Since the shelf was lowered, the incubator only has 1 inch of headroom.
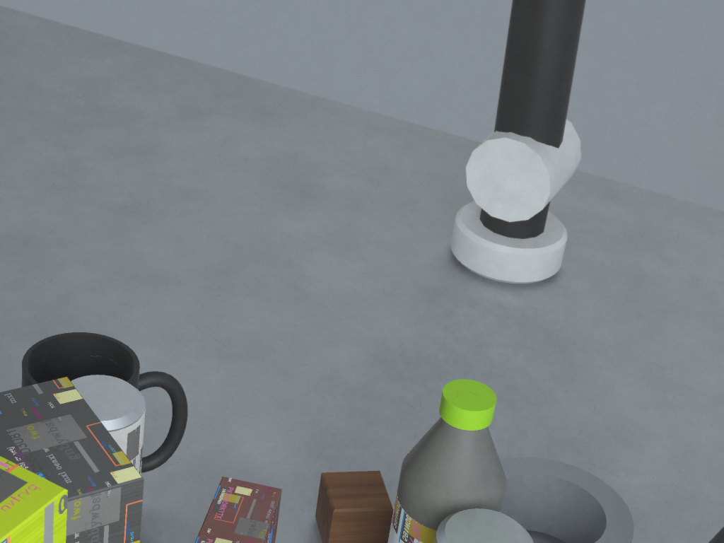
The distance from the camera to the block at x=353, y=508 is 38.1 inches.
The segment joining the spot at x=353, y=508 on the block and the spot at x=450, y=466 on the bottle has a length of 5.7 inches.
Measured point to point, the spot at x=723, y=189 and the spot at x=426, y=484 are 103.8 inches apart.
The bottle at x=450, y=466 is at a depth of 33.1 inches.
